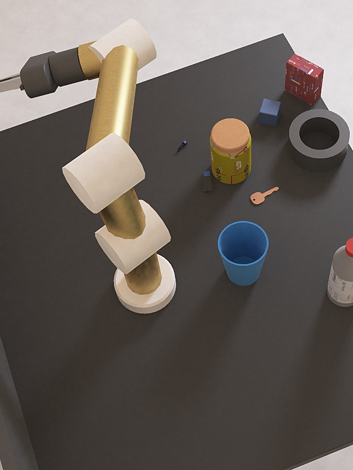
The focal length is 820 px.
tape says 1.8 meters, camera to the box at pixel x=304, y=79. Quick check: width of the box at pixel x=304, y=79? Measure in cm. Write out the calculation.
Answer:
Depth = 180.0 cm (your figure)
Edge pixels: (285, 69), (321, 89)
Apparent size = sqrt((321 - 285)^2 + (89 - 69)^2) = 41 px
True size = depth * apparent size / focal length = 180.0 * 41 / 820 = 9.0 cm
